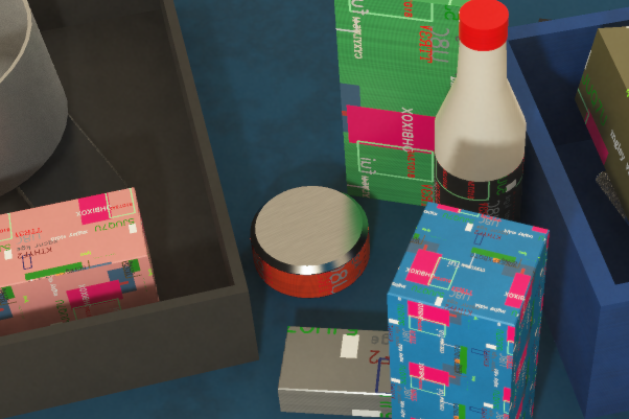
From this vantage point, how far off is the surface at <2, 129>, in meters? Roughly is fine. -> About 1.03 m
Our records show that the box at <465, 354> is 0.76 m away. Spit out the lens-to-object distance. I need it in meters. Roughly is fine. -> 0.76 m
